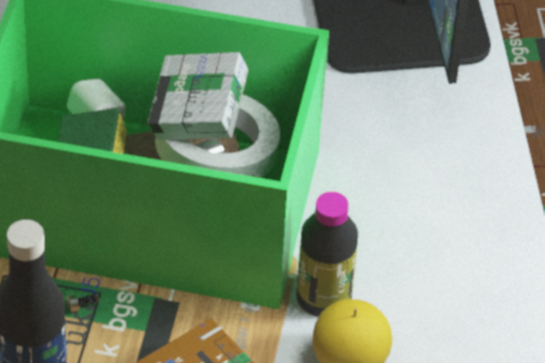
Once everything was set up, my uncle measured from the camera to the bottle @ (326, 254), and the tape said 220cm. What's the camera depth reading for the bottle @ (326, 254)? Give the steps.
Distance from the camera = 220.0 cm (given)
No estimate is needed, so the answer is 220.0 cm.
